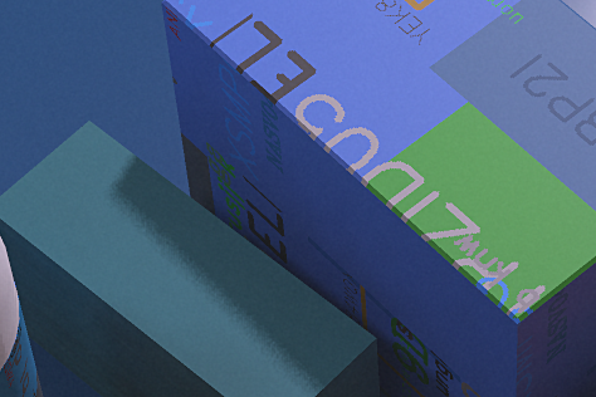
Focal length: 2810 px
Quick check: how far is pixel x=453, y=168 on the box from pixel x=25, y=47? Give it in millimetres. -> 170 mm
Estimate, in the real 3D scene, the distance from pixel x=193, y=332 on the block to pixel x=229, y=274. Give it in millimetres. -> 17 mm
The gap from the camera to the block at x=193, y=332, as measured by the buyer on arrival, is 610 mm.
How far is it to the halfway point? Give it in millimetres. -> 305 mm
